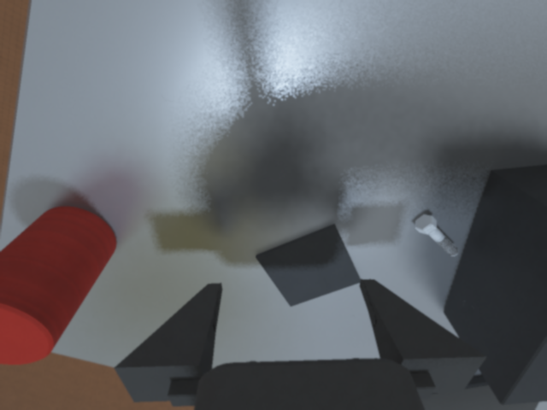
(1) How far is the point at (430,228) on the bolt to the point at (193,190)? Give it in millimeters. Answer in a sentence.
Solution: Between the point at (430,228) on the bolt and the point at (193,190), the distance is 126mm.
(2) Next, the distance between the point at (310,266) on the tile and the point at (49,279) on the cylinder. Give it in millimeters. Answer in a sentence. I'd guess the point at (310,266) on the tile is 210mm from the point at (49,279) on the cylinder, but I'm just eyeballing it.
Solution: The vector from the point at (310,266) on the tile to the point at (49,279) on the cylinder has a length of 127mm.
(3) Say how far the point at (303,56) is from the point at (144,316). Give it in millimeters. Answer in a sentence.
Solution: The distance from the point at (303,56) to the point at (144,316) is 188mm.
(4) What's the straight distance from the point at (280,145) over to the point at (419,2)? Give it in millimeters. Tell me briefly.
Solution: Straight-line distance, the point at (280,145) to the point at (419,2): 75mm.
